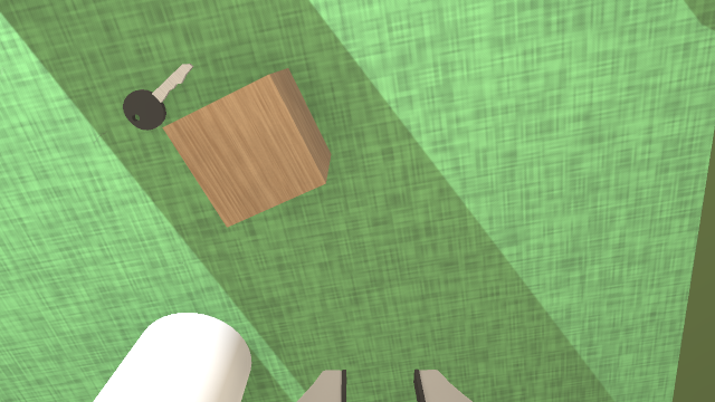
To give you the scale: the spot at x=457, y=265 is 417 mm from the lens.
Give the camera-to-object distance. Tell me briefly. 417 mm from the camera.
